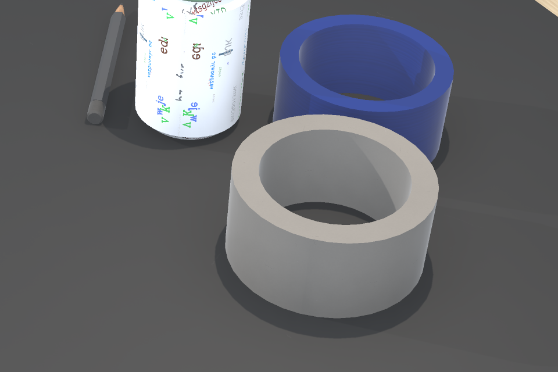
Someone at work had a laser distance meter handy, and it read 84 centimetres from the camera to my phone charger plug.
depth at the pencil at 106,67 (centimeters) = 82.1
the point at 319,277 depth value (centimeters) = 66.9
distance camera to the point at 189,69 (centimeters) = 75.1
